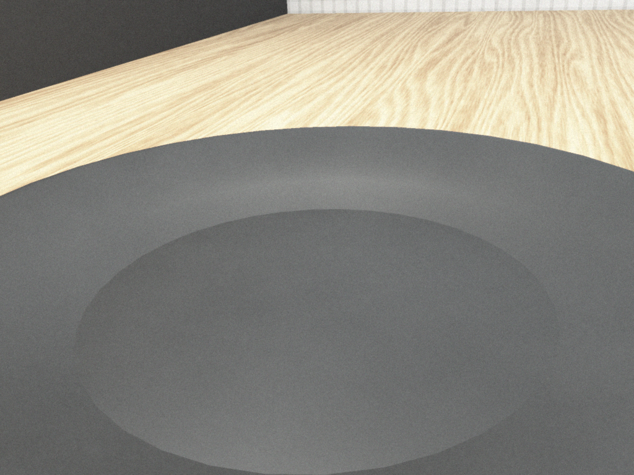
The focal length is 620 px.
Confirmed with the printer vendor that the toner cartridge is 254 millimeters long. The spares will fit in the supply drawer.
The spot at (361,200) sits 256 millimeters from the camera.
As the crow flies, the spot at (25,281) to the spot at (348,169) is 138 millimeters.
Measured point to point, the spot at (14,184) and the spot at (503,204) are 236 millimeters apart.
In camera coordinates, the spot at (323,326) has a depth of 175 millimeters.
